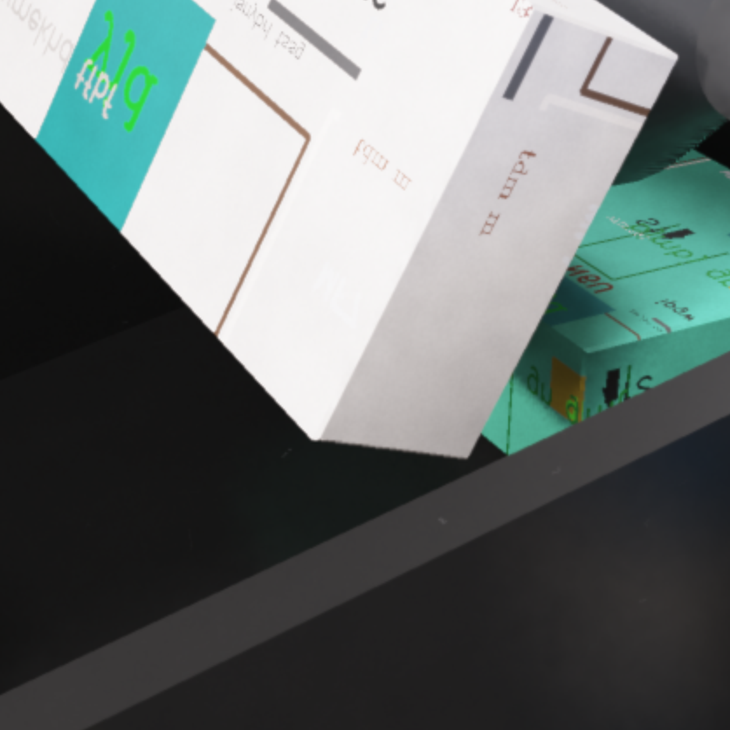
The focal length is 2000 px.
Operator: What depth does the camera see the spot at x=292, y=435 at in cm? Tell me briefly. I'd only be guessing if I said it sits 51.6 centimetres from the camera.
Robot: Around 57.7 centimetres.
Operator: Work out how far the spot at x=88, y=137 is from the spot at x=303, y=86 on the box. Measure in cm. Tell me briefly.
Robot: Approximately 7.3 centimetres.
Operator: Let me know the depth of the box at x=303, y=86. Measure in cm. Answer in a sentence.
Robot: It's 38.7 centimetres away.
